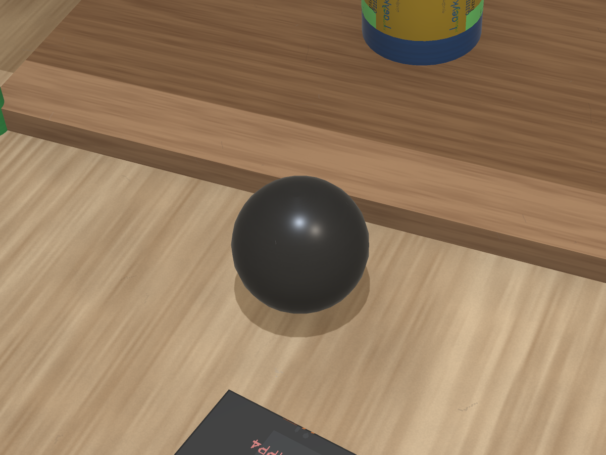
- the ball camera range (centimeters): 45.5
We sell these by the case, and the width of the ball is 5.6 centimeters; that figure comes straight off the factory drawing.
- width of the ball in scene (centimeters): 5.6
